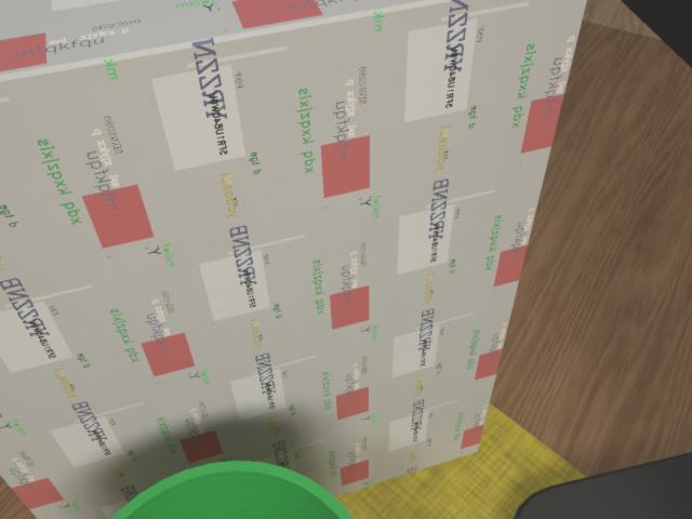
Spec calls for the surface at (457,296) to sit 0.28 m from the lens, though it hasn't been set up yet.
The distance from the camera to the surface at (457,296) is 0.213 m.
